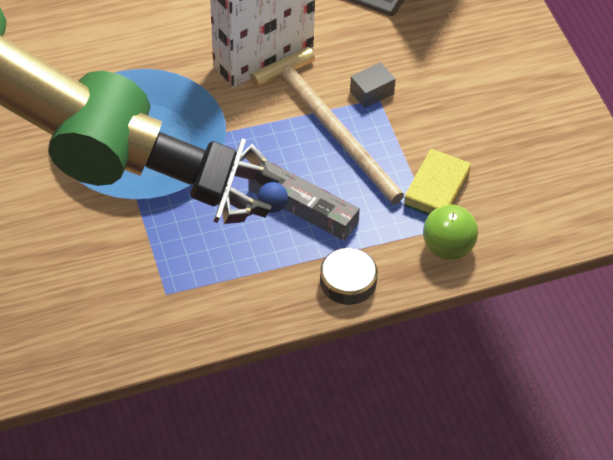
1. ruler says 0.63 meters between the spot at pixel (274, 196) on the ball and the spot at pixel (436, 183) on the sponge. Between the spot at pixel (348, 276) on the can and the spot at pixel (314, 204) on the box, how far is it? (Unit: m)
Approx. 0.19 meters.
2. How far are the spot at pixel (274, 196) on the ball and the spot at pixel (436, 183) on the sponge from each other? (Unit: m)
0.63 meters.
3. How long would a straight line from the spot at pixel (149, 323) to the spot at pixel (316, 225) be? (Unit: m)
Approx. 0.4 meters.
